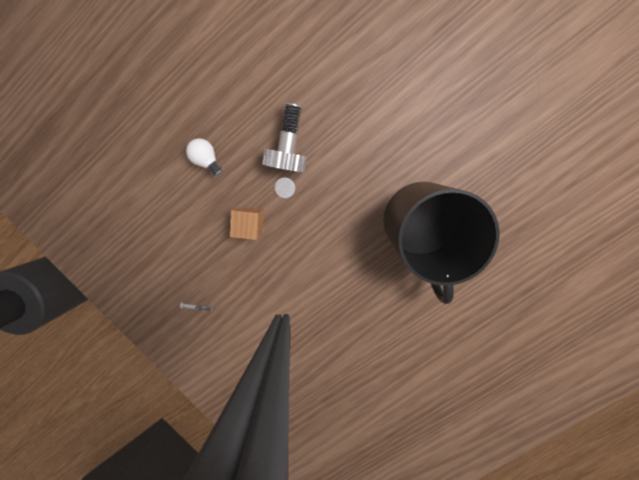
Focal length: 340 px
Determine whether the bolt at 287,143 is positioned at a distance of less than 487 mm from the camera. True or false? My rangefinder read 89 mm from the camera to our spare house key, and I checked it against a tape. True.
